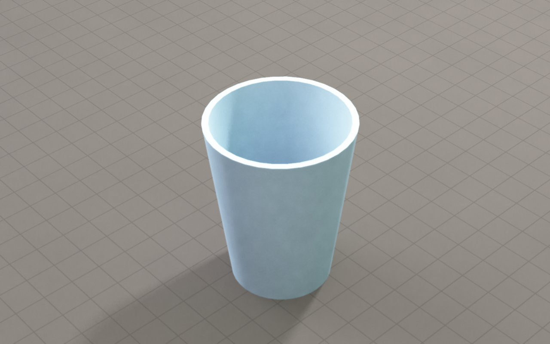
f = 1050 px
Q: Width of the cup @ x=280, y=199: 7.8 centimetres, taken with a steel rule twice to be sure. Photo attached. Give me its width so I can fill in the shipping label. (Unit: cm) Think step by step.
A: Physical span = 7.8 cm (given)
There's nothing to calculate: the width is 7.8 cm.
